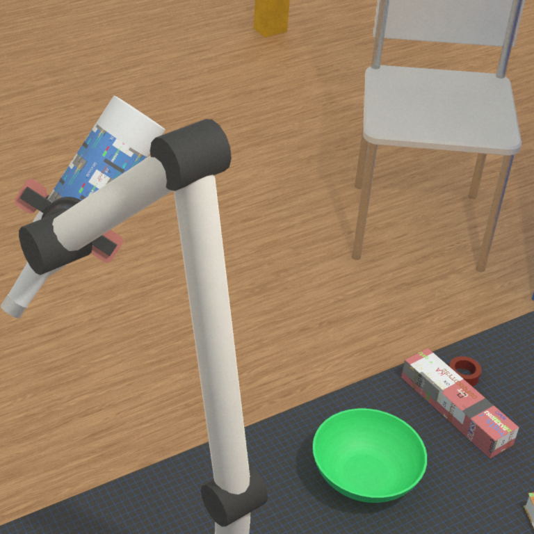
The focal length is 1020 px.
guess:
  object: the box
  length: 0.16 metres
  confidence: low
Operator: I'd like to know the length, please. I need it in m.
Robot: 0.19 metres
